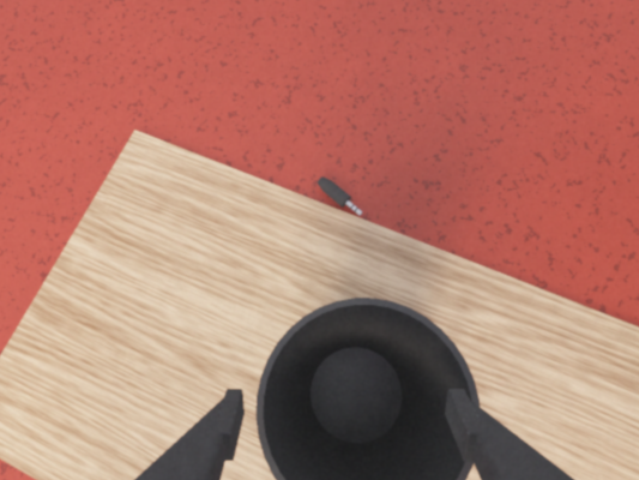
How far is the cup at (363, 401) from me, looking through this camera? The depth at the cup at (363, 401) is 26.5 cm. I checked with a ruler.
Based on your figure, 26.5 cm.
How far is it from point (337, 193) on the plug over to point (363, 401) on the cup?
14.2 cm
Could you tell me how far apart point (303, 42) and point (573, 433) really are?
It comes to 34.4 cm.
